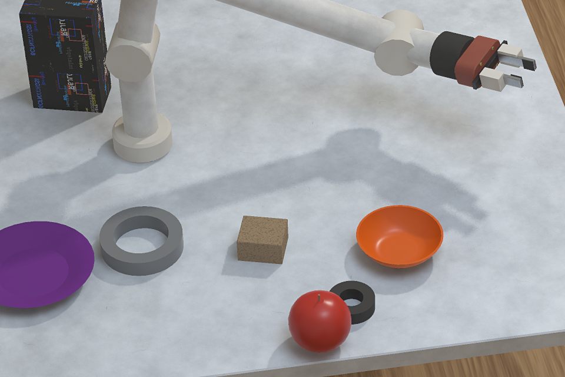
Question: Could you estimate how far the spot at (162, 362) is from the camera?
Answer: 2.5 m

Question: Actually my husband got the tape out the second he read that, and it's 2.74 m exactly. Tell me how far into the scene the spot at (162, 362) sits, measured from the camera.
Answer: 2.74 m

